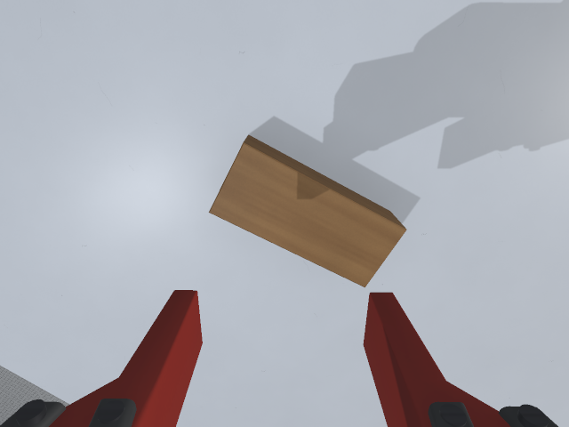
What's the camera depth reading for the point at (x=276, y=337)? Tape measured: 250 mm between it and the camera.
250 mm
